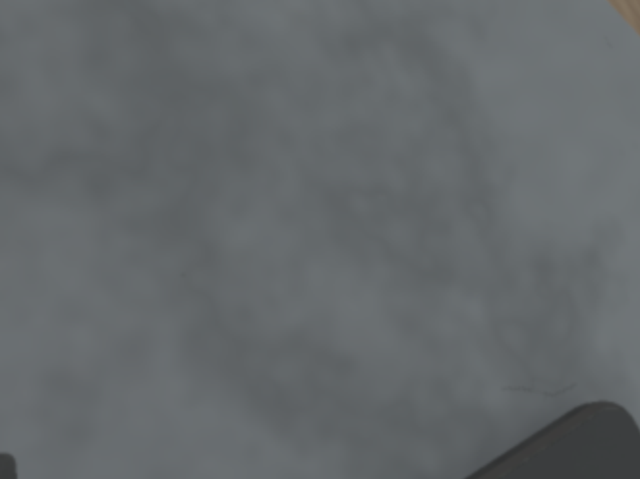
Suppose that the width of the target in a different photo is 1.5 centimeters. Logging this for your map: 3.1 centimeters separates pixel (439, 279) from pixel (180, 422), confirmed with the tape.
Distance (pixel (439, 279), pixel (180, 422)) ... 3.1 centimeters
